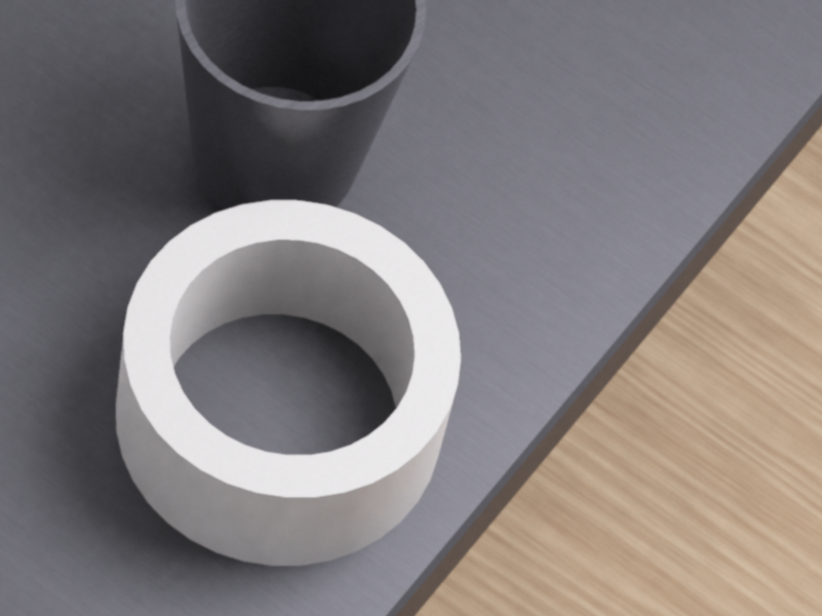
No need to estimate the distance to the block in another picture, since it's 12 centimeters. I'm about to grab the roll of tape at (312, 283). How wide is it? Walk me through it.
Depth: about 123.1 cm
Edge pixels: (121, 357), (449, 409)
Size in pixels = sqrt((449 - 121)^2 + (409 - 357)^2) = 332 px
Focal length: about 4020 px
True size = depth * size in pixels / focal length = 123.1 * 332 / 4020 = 10.2 cm
